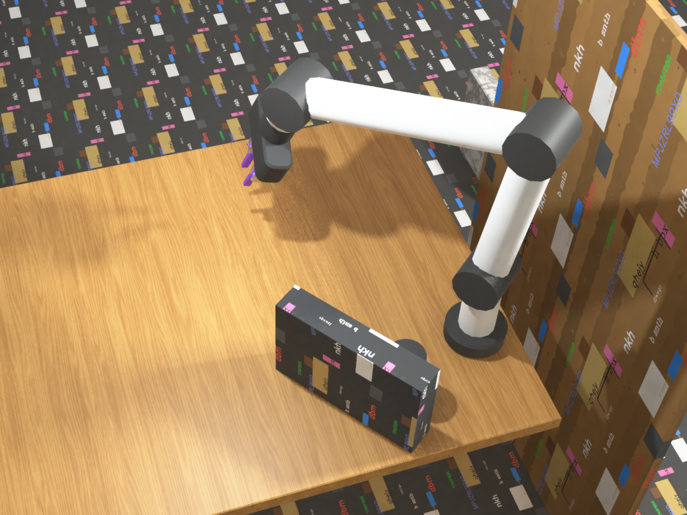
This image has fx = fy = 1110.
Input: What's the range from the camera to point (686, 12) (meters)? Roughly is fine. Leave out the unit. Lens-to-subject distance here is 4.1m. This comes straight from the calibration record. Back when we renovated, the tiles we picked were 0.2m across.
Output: 4.1
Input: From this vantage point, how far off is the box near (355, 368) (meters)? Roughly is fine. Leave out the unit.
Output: 1.8
